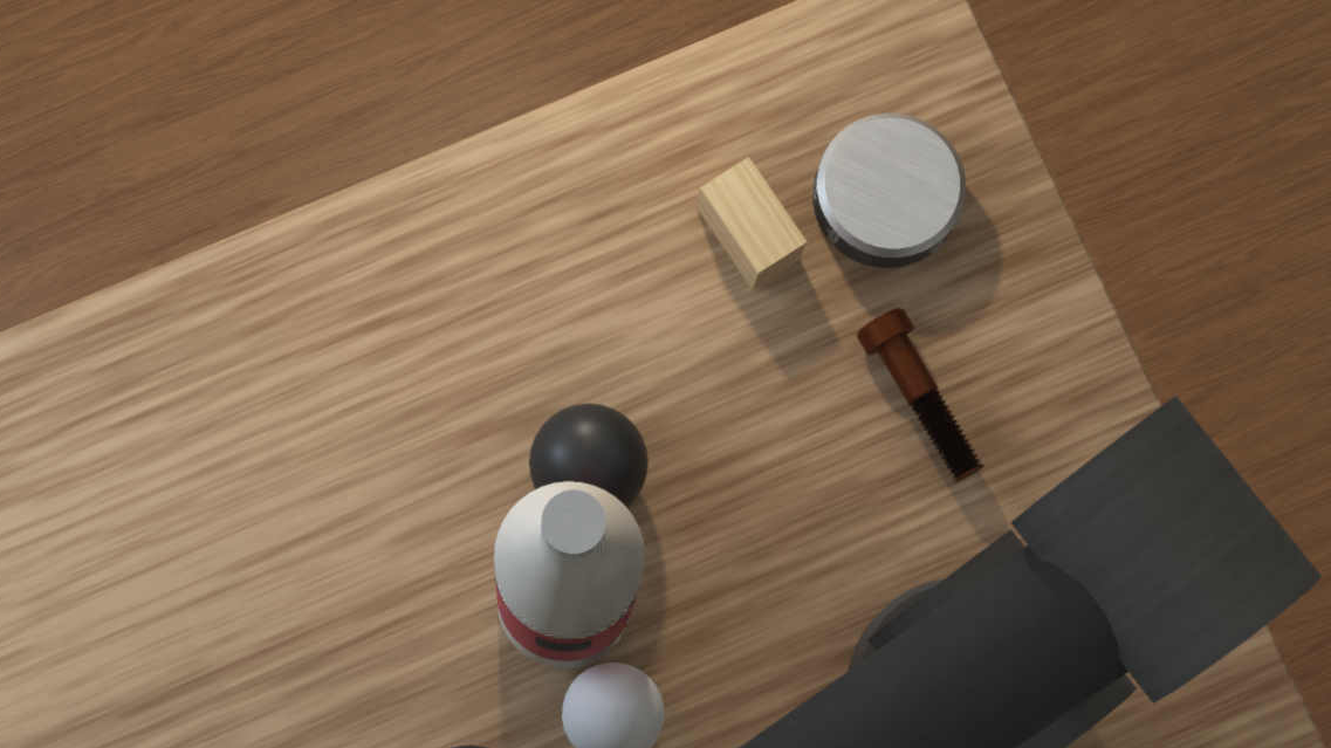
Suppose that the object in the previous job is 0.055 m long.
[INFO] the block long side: 0.06 m
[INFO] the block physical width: 0.04 m
